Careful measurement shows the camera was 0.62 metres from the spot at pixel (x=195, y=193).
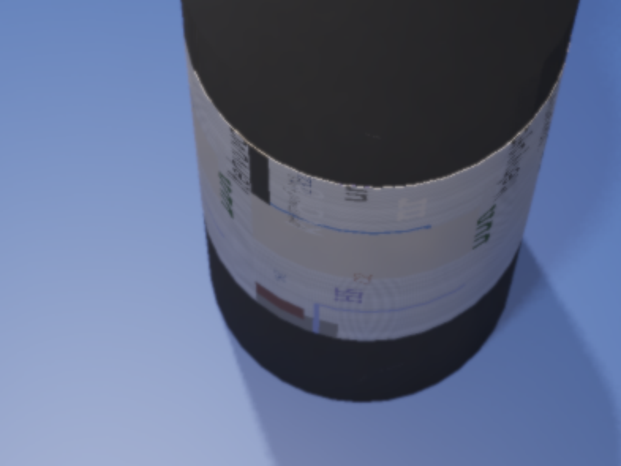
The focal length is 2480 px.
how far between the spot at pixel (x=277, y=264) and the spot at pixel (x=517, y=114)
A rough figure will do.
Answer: About 0.08 metres
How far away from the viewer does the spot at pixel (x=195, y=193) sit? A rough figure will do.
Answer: 0.62 metres
